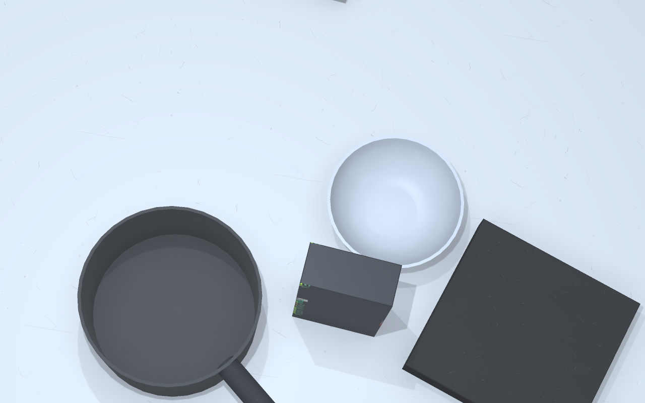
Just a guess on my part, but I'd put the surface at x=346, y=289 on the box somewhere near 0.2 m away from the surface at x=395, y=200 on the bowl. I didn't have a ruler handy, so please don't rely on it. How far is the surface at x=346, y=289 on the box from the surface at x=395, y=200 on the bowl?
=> Around 0.21 m
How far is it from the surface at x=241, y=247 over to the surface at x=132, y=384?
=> Around 0.17 m
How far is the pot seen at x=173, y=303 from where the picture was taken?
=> Around 1.37 m
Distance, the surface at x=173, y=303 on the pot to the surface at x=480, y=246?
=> Around 0.31 m
